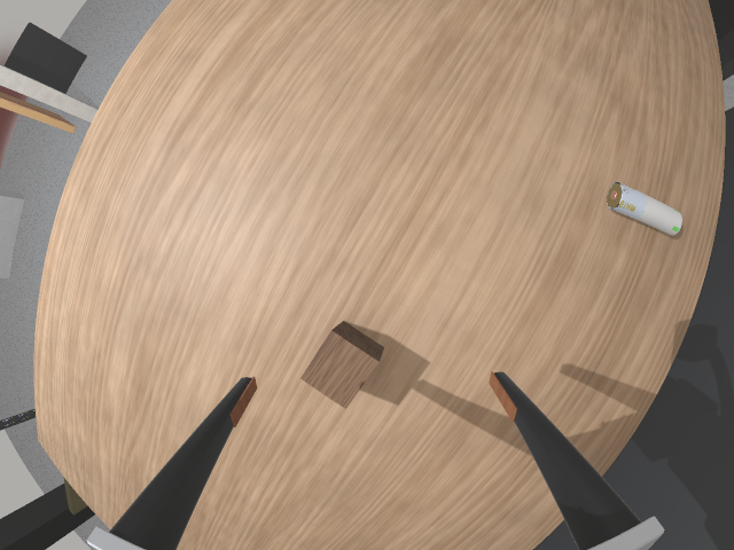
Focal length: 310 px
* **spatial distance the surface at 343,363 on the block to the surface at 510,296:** 117 millimeters
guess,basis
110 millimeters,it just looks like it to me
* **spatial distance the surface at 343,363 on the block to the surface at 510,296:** 117 millimeters
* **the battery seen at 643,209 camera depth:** 158 millimeters
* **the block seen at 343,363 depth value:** 173 millimeters
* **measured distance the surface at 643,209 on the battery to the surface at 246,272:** 295 millimeters
